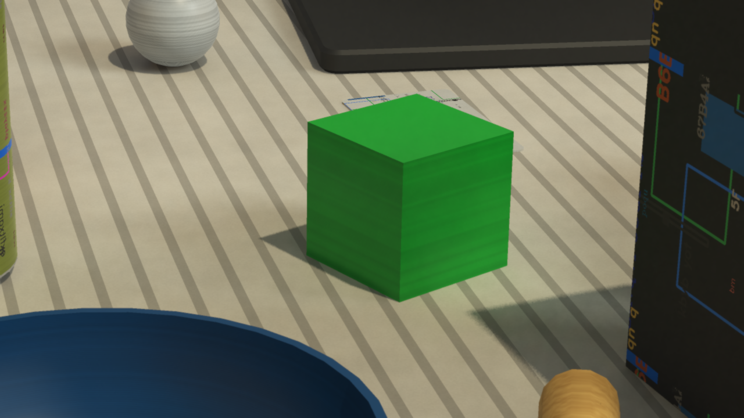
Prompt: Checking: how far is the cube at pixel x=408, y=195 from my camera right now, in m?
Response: Approximately 0.701 meters

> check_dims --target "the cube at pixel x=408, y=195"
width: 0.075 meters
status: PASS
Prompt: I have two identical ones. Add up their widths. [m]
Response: 0.15 meters

